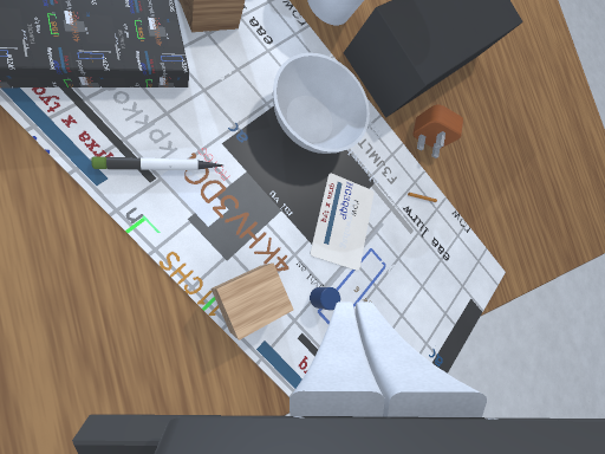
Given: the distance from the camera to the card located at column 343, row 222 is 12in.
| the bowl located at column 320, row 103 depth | 12.4in |
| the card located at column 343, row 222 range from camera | 12in |
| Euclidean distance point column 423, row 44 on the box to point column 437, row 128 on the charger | 3.3in |
